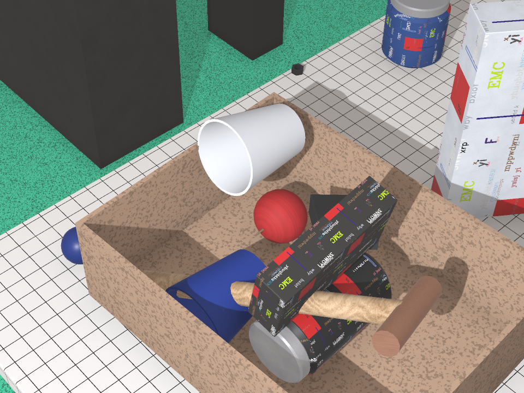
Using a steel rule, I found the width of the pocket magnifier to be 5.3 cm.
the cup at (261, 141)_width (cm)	8
